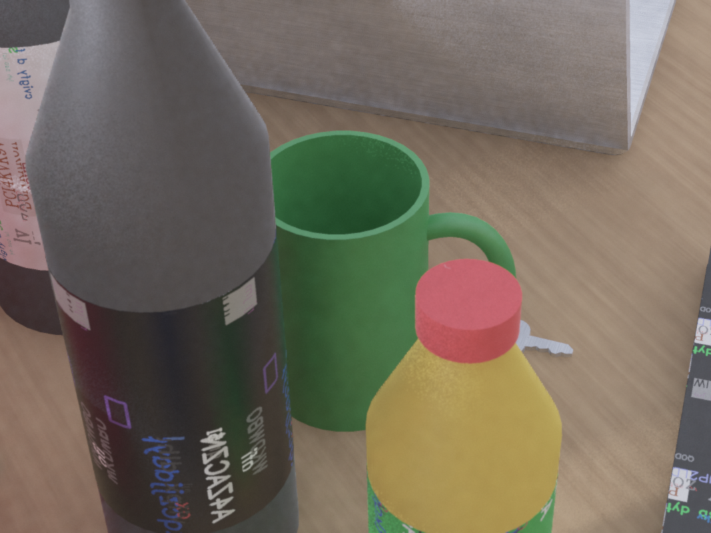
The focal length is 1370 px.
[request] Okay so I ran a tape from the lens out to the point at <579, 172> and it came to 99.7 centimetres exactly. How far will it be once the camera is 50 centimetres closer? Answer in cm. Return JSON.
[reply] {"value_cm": 49.7}
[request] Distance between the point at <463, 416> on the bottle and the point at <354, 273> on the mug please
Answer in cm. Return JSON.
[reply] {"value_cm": 20.2}
